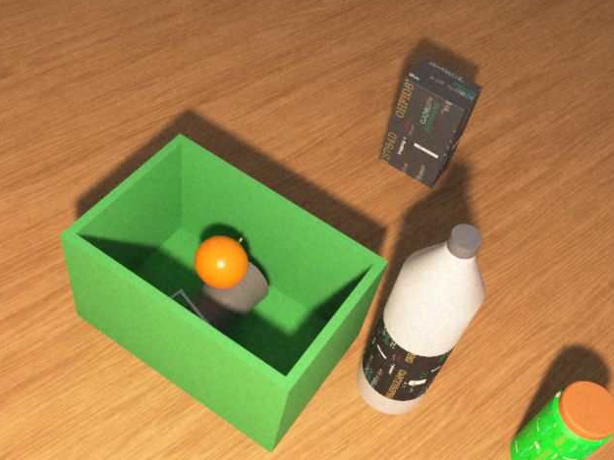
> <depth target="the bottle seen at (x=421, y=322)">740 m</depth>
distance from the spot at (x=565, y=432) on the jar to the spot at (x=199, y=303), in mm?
About 435 millimetres.
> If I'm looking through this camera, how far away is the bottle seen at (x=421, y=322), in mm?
I think there's been a mix-up: it looks like 737 millimetres, not 740 m.
